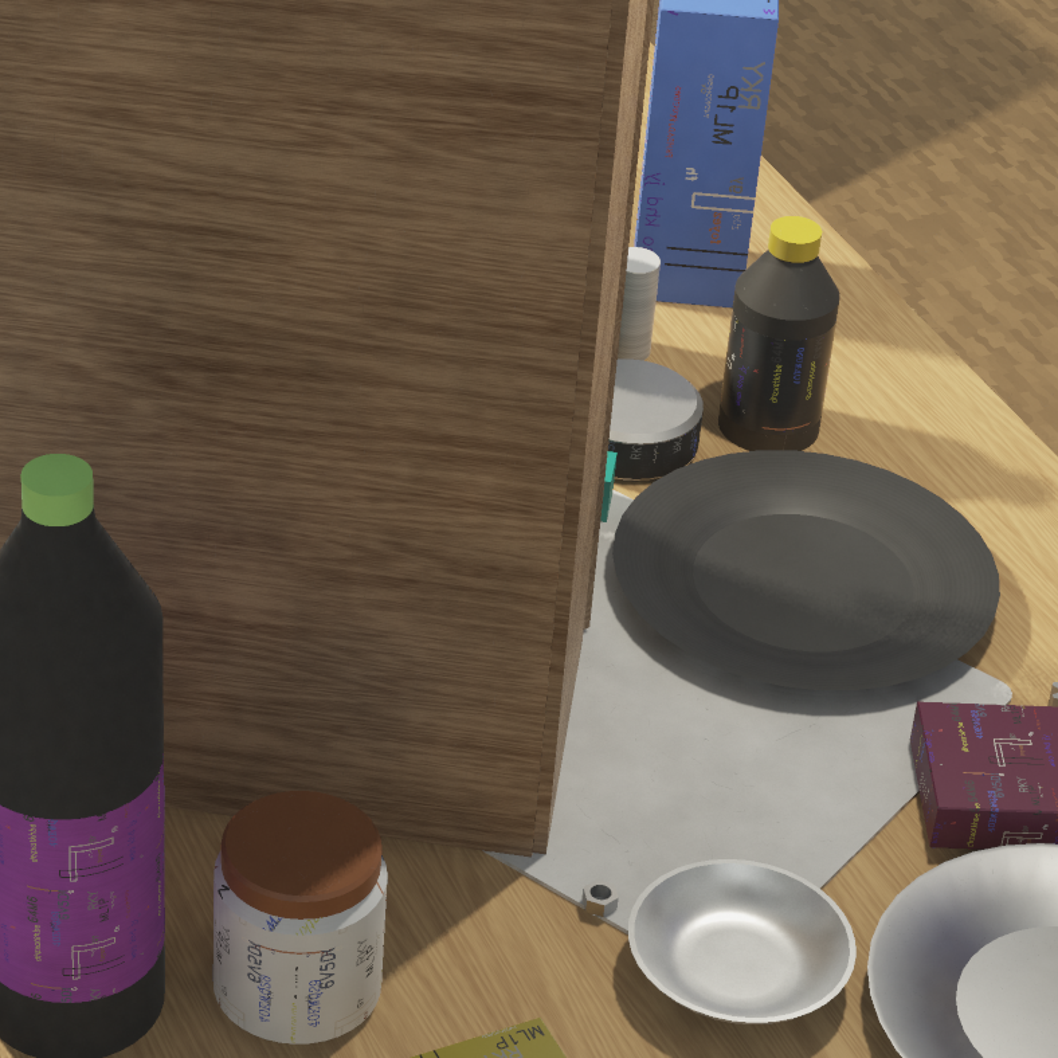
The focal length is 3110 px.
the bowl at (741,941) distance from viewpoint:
5 ft
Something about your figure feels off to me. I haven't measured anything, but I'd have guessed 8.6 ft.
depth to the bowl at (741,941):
5 ft
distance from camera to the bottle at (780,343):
6 ft
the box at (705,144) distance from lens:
6.3 ft
